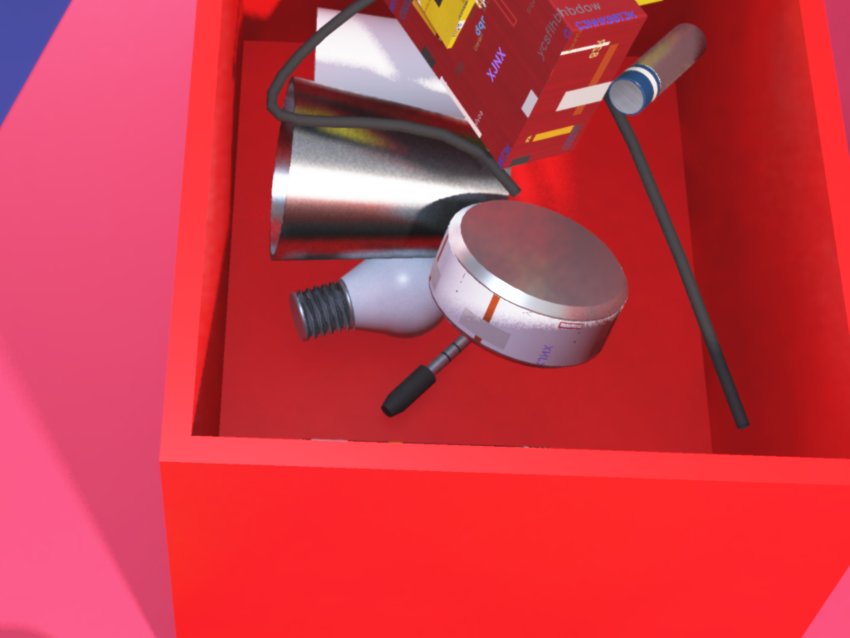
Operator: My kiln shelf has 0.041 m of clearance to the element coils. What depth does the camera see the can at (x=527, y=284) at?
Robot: 0.791 m
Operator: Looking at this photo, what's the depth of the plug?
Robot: 0.899 m
